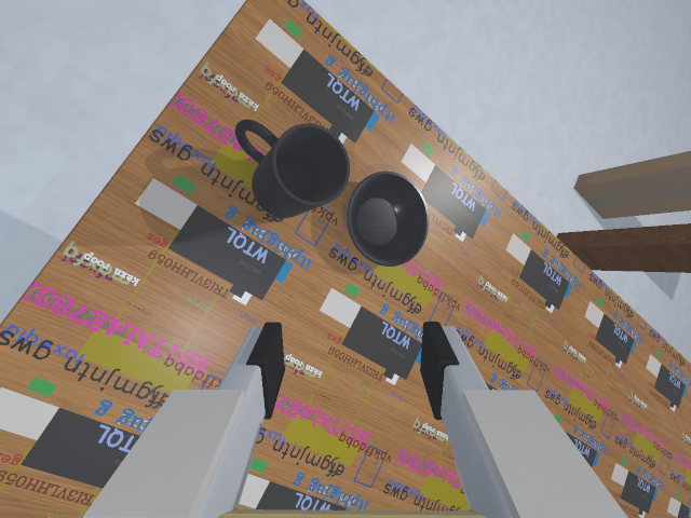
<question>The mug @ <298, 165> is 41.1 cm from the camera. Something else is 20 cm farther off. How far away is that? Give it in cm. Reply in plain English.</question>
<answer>That would be 61.1 cm.</answer>
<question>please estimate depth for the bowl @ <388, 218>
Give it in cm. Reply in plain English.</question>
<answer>The bowl @ <388, 218> has a depth from the camera of 46 cm.</answer>
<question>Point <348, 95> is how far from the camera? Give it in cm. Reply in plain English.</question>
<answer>The scene depth at point <348, 95> is 44.2 cm.</answer>
